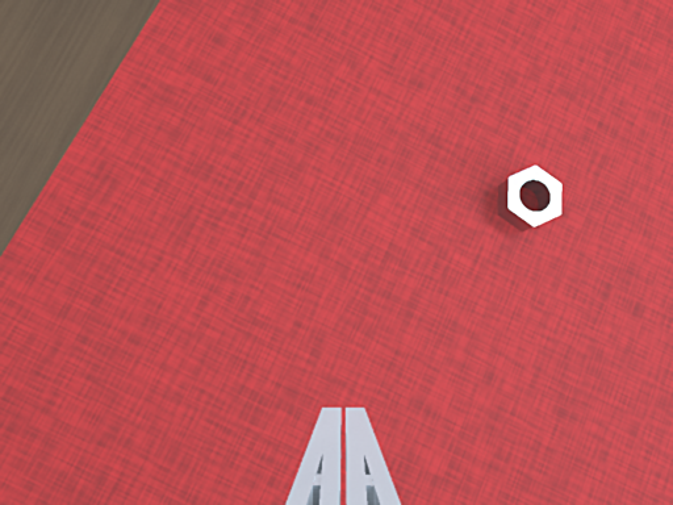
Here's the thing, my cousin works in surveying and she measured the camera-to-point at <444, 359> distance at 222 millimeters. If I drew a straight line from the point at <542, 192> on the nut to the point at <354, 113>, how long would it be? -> ~83 millimeters
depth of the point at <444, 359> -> 222 millimeters
